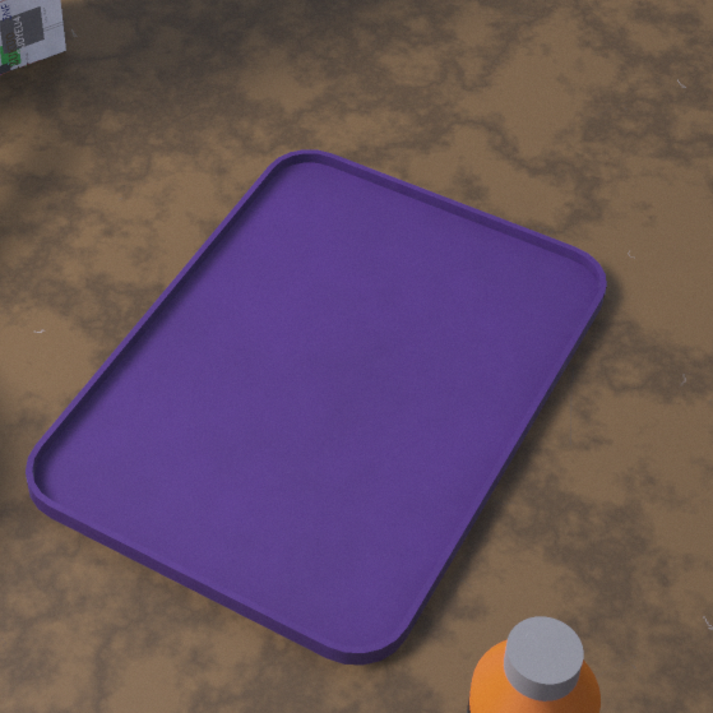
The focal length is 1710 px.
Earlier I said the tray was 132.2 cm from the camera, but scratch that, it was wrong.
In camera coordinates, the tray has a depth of 89.4 cm.
